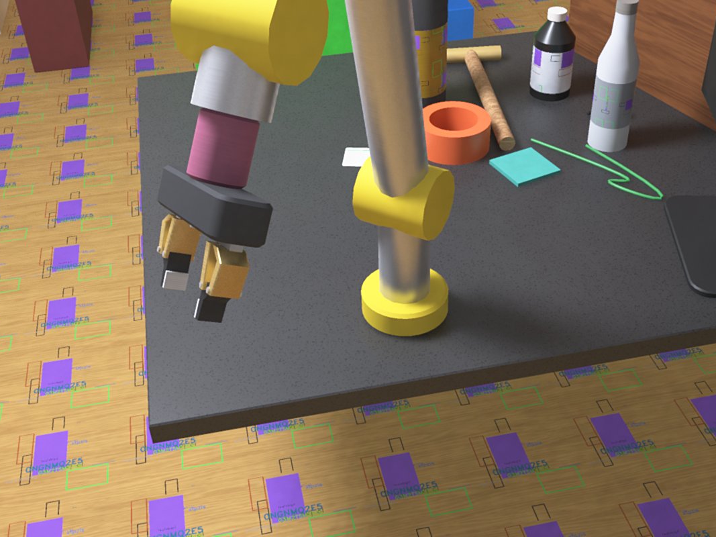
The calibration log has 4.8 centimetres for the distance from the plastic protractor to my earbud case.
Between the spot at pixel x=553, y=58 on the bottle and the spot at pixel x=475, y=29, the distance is 214.5 centimetres.
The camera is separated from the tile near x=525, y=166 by 137.8 centimetres.
